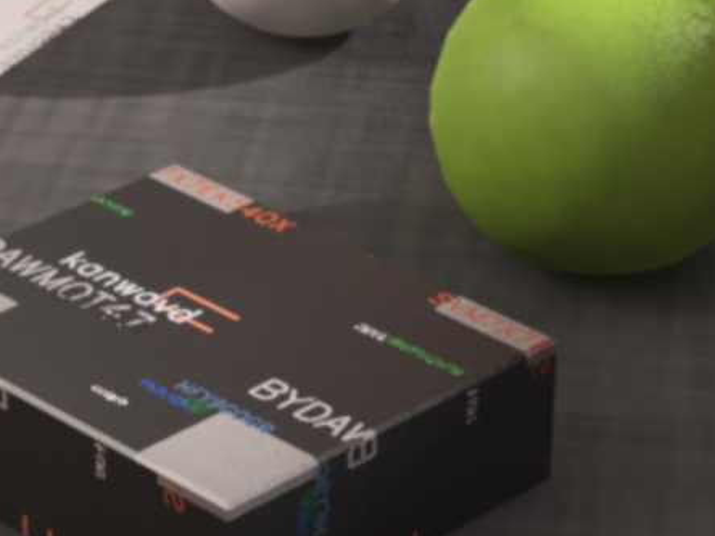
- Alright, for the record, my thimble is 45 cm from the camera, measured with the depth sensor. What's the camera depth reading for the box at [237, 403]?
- It's about 54.1 cm away.
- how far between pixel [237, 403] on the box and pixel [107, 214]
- The distance is about 6.8 cm.
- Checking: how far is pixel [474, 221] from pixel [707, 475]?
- approx 7.8 cm
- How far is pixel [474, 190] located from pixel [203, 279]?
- My estimate is 6.6 cm.
